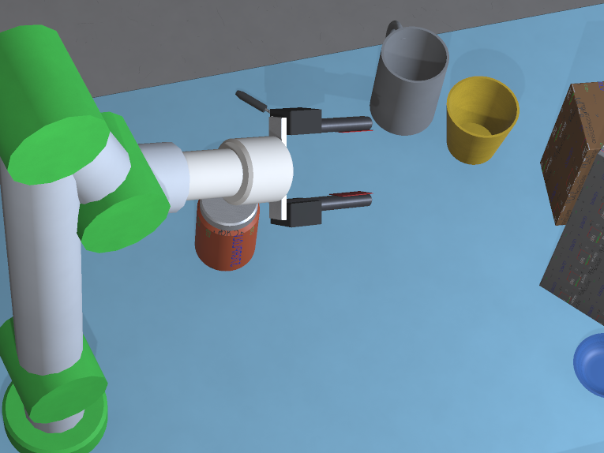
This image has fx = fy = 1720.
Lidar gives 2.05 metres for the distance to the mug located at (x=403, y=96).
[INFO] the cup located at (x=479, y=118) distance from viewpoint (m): 2.13
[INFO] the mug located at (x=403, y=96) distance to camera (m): 2.05
